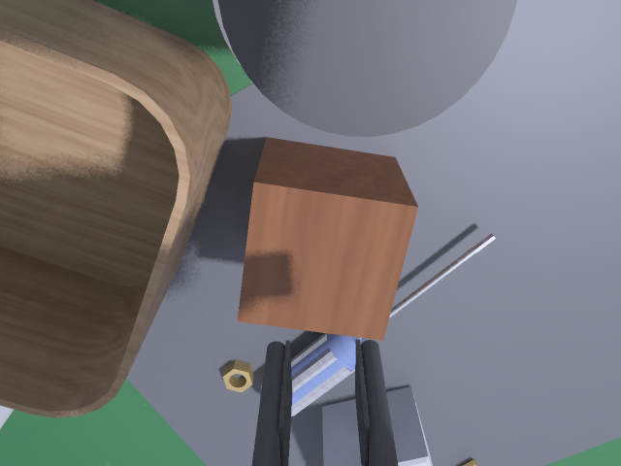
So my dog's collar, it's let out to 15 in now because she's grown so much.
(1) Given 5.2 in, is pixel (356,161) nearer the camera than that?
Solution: No
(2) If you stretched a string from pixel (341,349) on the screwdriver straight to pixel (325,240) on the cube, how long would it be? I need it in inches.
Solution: Roughly 3.1 in
